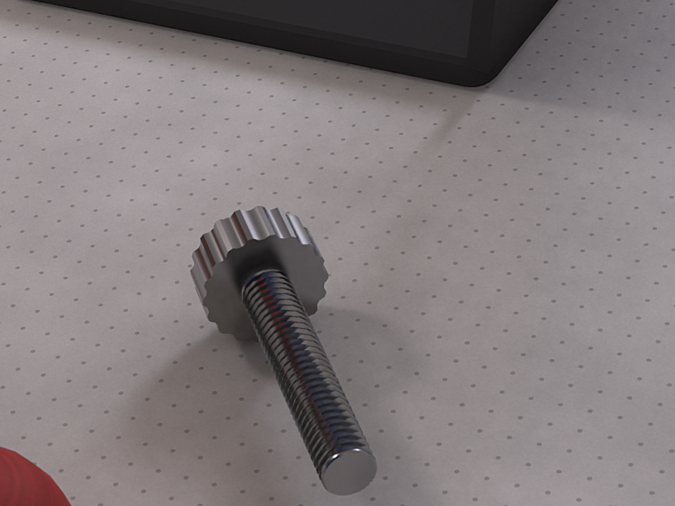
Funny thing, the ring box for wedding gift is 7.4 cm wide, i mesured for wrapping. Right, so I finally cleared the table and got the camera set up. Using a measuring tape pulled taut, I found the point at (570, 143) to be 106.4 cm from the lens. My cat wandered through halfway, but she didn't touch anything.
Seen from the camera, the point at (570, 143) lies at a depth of 106.4 cm.
